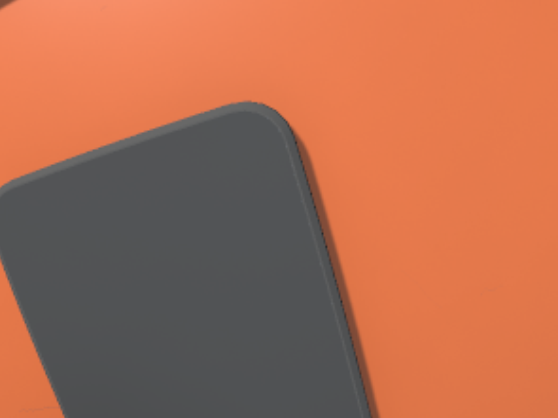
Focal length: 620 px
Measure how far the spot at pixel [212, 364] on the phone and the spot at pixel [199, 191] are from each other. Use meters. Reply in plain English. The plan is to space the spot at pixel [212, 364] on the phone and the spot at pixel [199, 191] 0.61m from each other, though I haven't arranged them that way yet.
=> Around 0.04m.
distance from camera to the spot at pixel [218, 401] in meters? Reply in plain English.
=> Looks like 0.141m.
